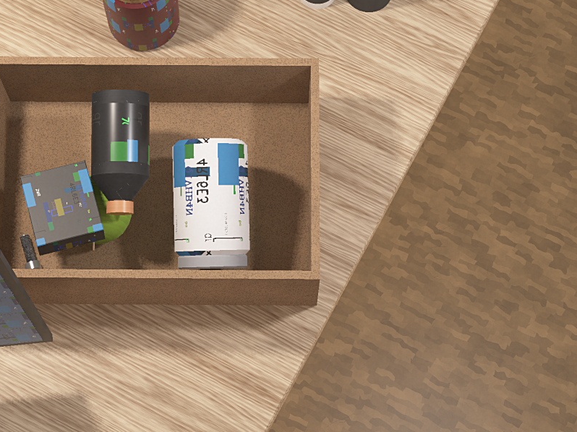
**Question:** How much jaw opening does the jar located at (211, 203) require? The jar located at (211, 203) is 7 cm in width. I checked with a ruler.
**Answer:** 7 cm.

